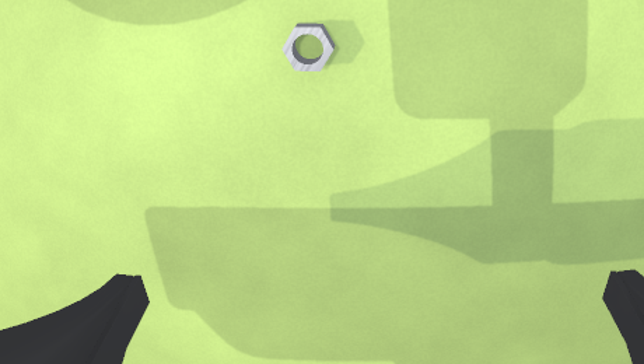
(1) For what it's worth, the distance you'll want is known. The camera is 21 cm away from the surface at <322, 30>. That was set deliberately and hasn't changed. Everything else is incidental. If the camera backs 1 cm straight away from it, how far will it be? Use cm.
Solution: 22 cm.
